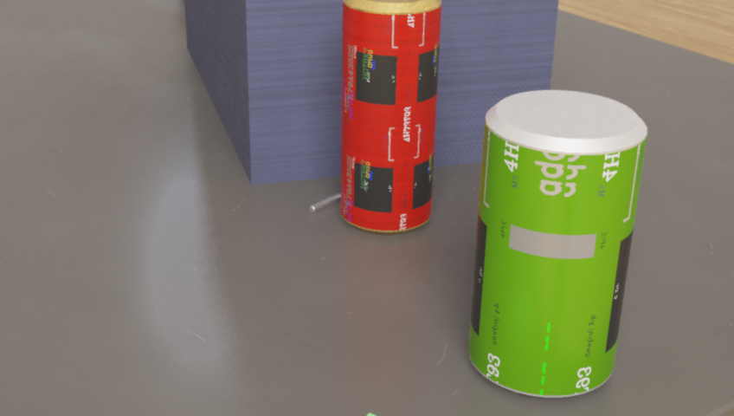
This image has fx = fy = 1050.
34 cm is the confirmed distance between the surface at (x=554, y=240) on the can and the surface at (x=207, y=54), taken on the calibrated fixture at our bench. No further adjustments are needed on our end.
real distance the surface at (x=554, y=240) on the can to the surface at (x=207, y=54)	34 cm
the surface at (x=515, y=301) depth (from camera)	34 cm
